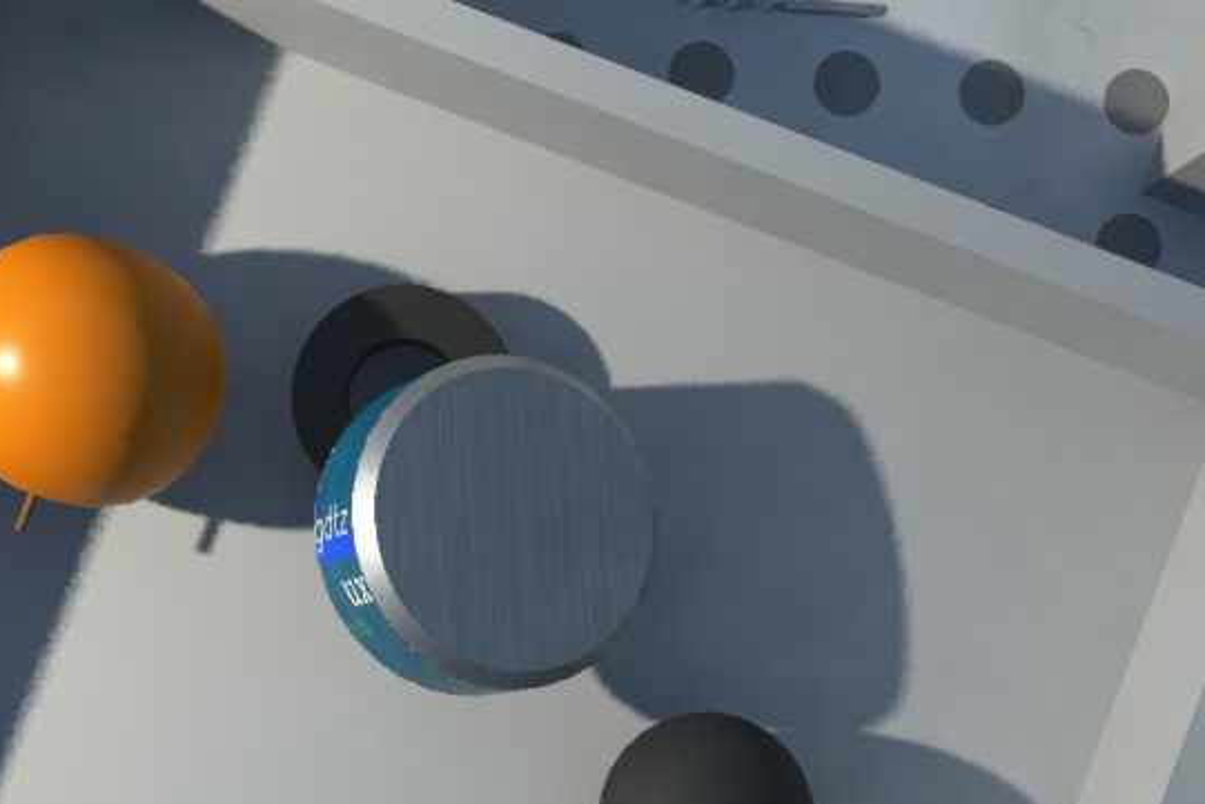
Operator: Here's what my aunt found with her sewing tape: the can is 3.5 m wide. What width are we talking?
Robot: 3.5 m can't be right. It looks like about 3.5in.
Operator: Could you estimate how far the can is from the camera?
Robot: 23.2in.
